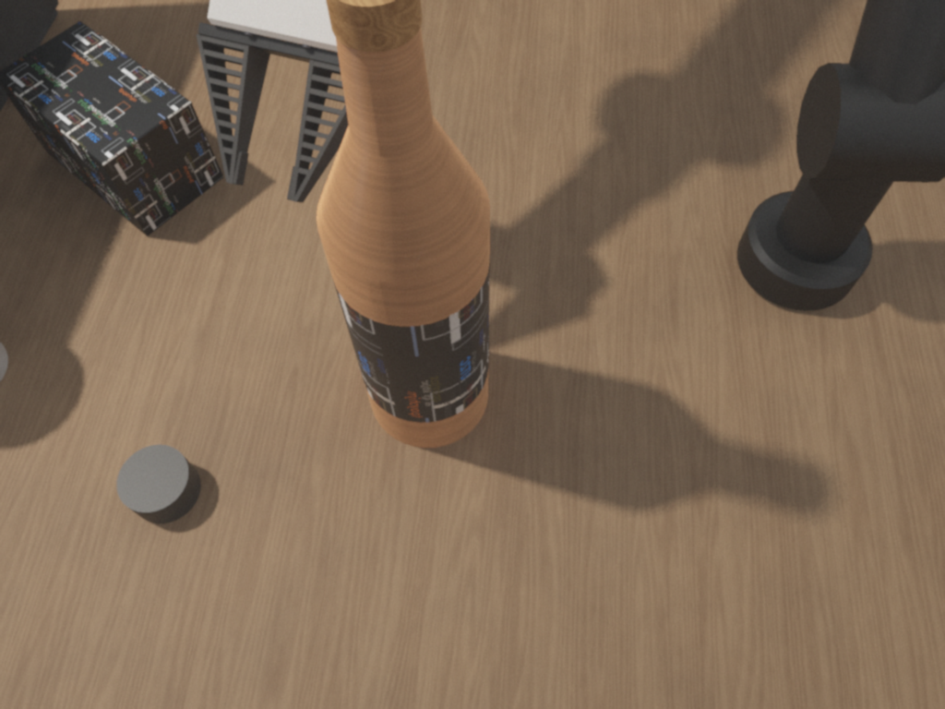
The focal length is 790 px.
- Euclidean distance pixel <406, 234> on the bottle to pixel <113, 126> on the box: 31 centimetres
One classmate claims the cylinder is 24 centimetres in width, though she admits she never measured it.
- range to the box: 52 centimetres
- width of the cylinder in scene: 5 centimetres
